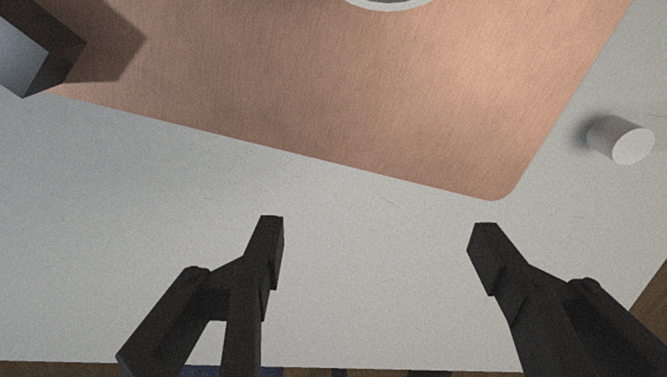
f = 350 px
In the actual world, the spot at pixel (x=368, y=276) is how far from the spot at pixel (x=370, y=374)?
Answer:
187cm.
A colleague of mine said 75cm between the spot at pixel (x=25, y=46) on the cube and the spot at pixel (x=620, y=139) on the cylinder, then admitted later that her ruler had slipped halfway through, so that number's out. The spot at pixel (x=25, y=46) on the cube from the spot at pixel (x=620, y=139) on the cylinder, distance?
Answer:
36cm.
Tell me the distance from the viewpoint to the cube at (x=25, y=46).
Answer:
18cm.
